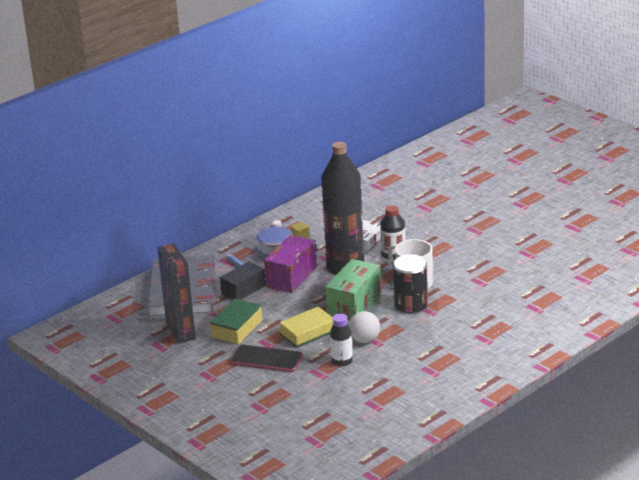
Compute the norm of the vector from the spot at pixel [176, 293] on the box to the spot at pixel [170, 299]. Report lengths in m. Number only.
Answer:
0.04
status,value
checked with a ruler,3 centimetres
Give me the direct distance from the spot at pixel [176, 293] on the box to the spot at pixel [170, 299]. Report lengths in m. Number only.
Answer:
0.03
